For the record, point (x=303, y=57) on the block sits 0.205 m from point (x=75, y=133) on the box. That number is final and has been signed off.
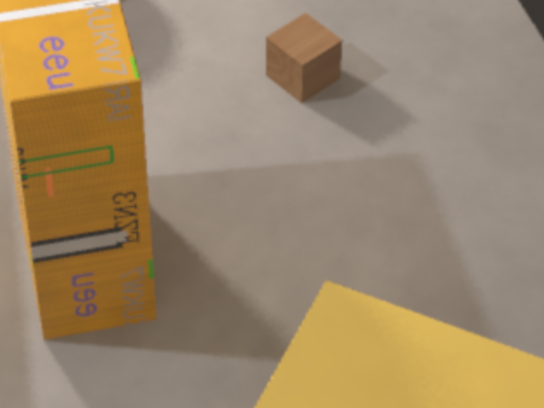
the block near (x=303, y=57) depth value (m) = 0.884
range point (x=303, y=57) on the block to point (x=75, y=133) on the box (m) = 0.205
